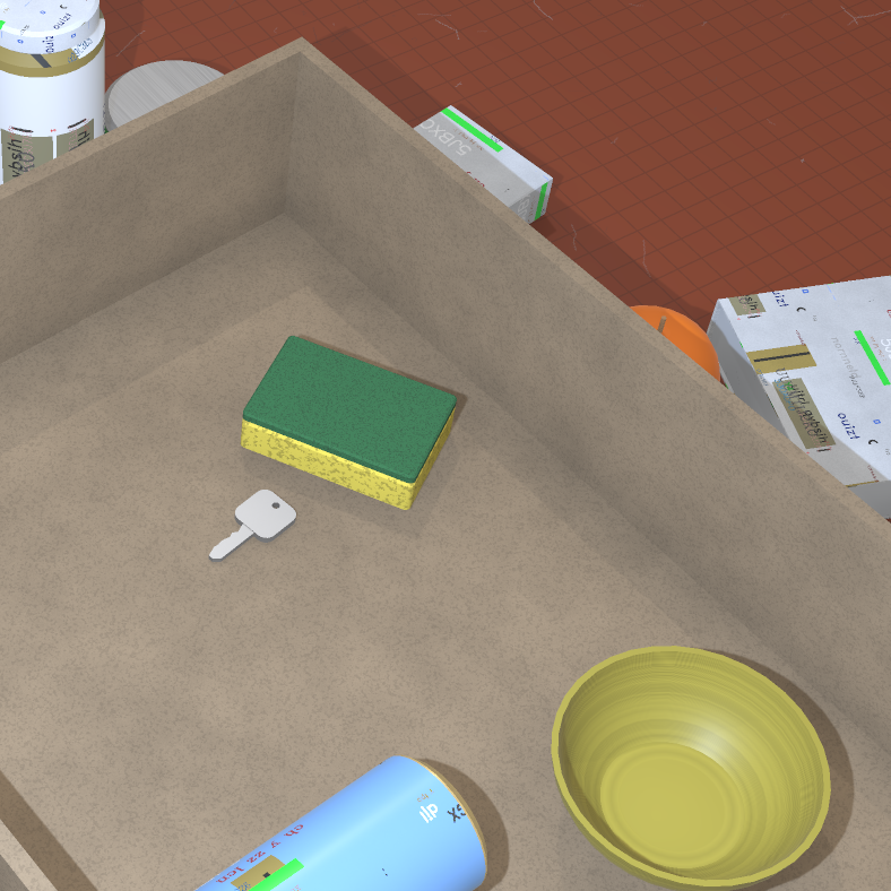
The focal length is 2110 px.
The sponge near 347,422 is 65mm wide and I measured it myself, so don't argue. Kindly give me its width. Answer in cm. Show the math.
True size ≈ 6.5 cm (from the question)
No estimate is needed, so the answer is 6.5 cm.
